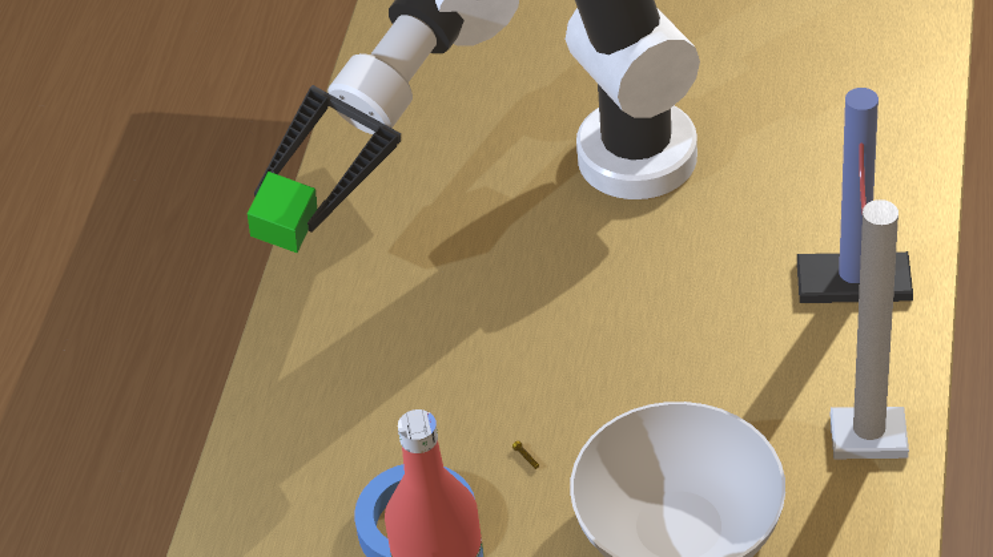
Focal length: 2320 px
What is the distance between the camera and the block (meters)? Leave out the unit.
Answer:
2.19
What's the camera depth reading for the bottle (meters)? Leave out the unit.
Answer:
1.84
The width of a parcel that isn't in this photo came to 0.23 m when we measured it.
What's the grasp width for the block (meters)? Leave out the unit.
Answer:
0.06
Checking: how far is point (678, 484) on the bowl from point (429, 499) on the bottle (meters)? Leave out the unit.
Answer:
0.35
